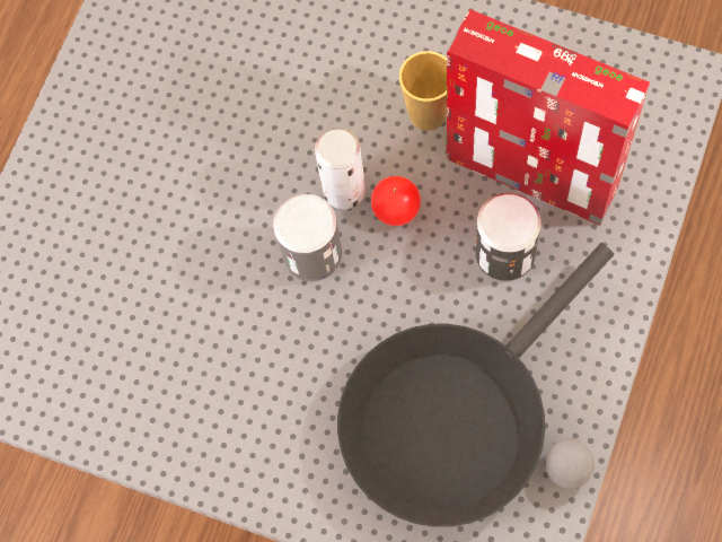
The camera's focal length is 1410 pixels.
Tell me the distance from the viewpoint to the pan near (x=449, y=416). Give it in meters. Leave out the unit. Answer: 1.67
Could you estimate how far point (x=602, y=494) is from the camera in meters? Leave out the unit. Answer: 2.43
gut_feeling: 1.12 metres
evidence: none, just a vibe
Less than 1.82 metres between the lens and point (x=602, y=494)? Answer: nope
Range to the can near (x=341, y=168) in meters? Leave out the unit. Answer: 1.64
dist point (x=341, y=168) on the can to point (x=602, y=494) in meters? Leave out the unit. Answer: 1.03
